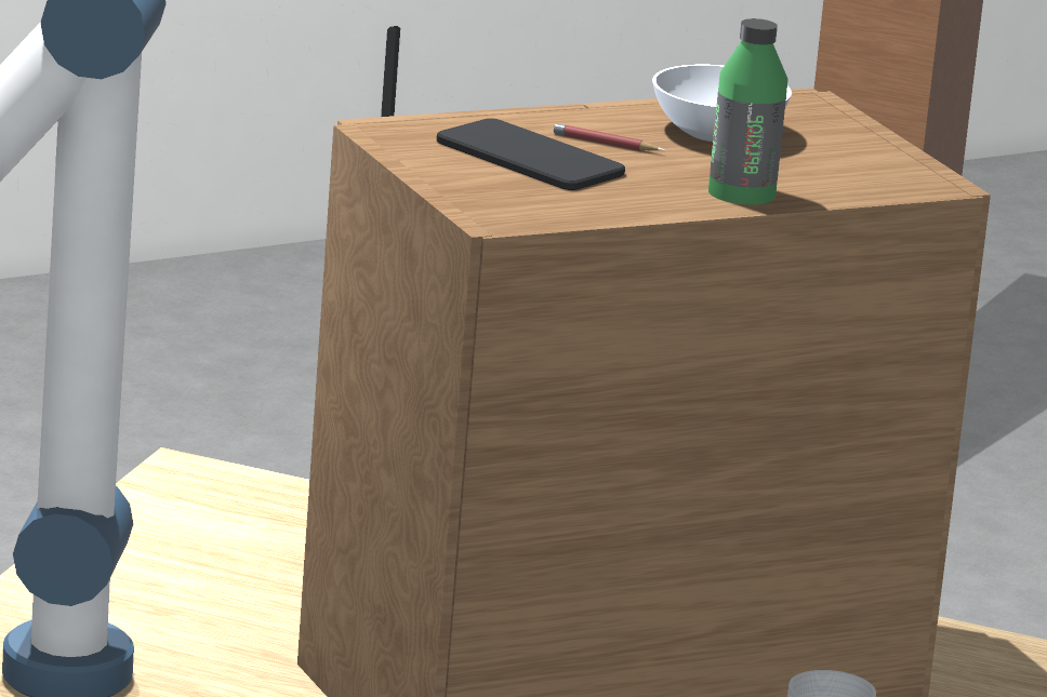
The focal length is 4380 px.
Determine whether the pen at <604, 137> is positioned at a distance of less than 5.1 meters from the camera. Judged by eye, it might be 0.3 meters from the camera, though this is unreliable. yes
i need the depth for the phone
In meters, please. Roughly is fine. 3.7 meters
